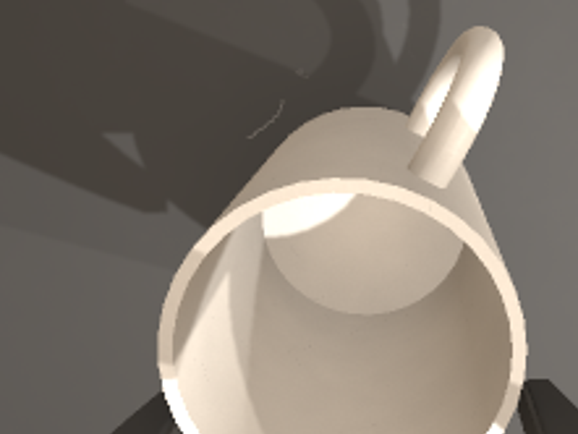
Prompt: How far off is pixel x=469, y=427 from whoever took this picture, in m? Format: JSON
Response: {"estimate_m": 0.17}

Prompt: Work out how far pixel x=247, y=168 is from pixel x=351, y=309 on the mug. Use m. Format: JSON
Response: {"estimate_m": 0.062}

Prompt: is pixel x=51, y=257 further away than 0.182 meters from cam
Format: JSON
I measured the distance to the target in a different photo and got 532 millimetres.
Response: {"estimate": true}

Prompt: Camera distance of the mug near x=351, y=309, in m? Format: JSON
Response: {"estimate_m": 0.267}

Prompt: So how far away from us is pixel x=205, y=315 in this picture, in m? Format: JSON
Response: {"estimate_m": 0.189}

